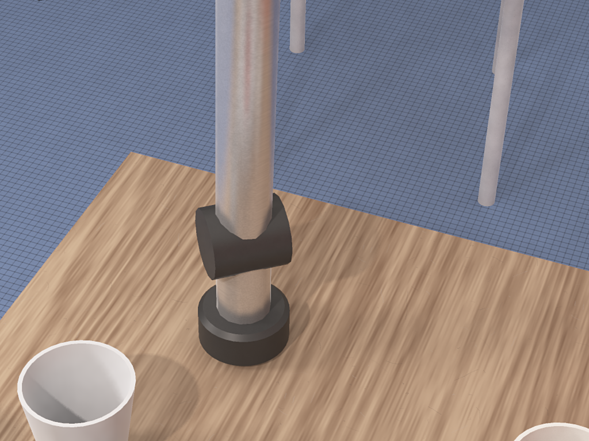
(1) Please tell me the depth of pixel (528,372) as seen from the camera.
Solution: 43.7 inches.
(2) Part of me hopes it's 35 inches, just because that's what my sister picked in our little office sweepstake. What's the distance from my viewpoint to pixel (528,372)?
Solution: 43.7 inches.
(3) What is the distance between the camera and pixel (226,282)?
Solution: 42.2 inches.
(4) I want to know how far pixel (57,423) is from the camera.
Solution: 37.4 inches.
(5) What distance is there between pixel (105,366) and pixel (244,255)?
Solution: 5.1 inches.
